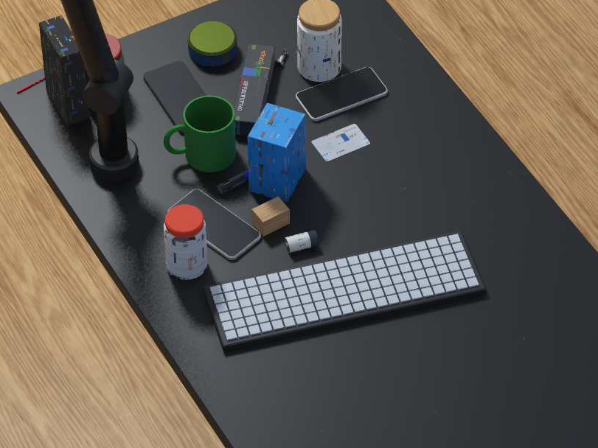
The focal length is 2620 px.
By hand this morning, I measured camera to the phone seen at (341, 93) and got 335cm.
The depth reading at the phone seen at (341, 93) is 335cm.
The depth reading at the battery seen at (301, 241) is 317cm.
